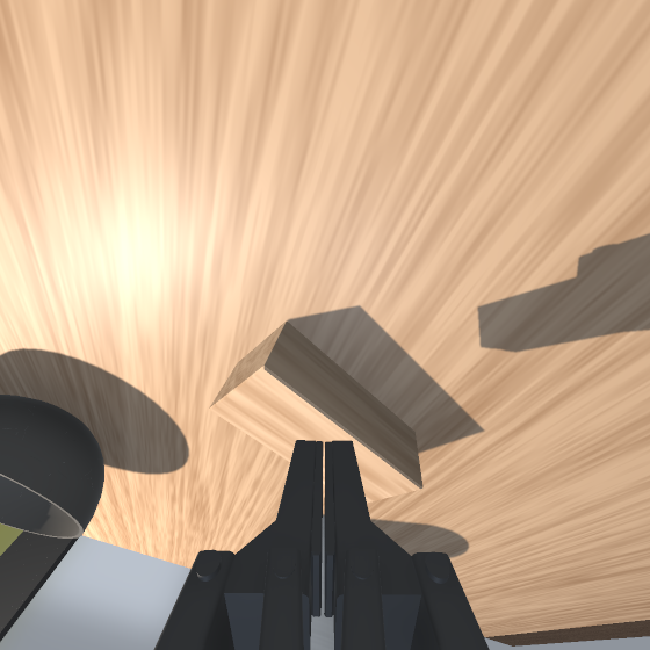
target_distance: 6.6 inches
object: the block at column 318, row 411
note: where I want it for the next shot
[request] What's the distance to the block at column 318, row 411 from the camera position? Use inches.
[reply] 4.7
